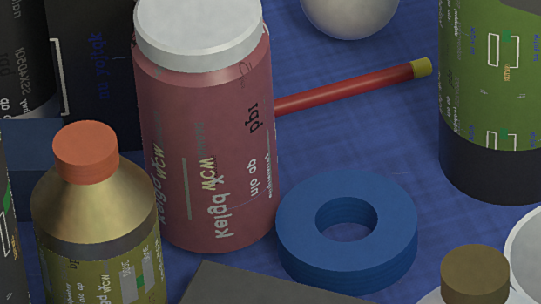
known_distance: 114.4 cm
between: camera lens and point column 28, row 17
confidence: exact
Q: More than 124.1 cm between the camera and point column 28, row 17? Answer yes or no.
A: No.
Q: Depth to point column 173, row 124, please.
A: 106.5 cm.
